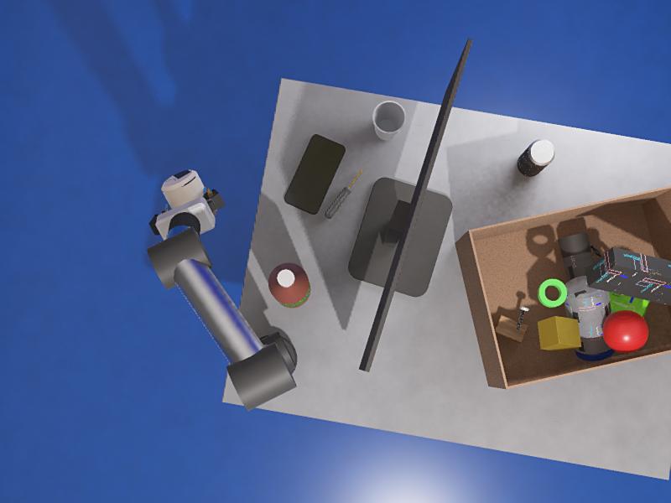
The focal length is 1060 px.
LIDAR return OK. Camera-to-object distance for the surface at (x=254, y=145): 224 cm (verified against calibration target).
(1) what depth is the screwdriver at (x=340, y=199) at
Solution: 168 cm
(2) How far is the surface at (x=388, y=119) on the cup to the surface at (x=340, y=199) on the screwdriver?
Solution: 15 cm
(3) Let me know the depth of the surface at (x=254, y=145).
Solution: 224 cm
